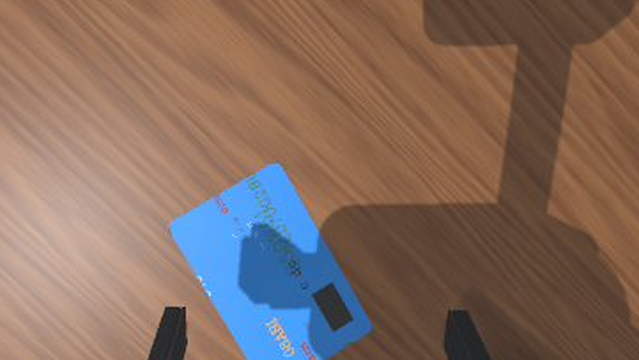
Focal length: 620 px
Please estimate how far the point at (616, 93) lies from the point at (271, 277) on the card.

179 mm

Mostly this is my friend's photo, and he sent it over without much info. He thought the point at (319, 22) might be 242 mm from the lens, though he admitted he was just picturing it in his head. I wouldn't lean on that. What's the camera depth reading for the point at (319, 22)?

263 mm

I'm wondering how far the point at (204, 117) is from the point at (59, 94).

58 mm

